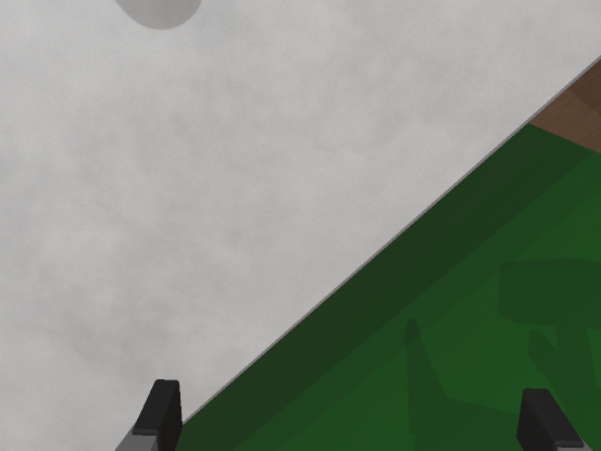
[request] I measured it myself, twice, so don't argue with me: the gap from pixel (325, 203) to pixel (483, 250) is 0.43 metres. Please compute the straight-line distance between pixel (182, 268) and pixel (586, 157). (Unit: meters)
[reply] 0.54
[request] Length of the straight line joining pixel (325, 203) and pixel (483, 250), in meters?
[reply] 0.43
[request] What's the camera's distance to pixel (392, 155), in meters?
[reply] 0.313
